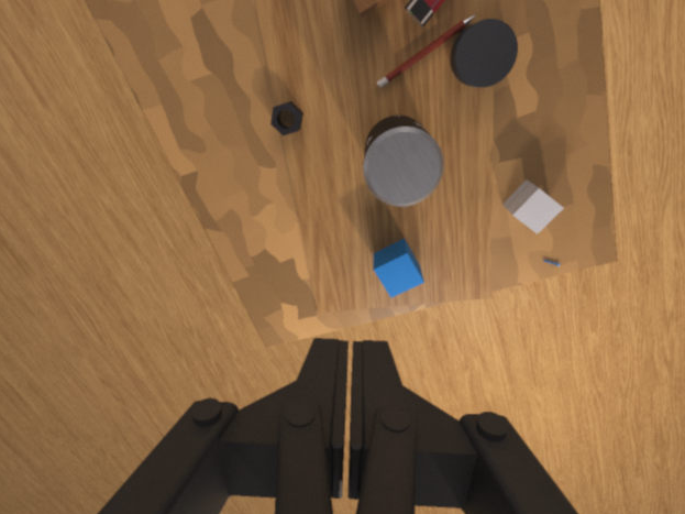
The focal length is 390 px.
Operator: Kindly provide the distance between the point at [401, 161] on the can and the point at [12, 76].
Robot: ~126.7 cm
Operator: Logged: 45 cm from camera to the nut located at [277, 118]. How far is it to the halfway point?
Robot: 22.5 cm
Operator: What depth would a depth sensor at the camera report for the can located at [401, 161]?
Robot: ~36.2 cm
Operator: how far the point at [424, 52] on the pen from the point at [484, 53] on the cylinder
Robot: ~6.1 cm
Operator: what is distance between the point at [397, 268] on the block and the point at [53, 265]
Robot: ~140.1 cm
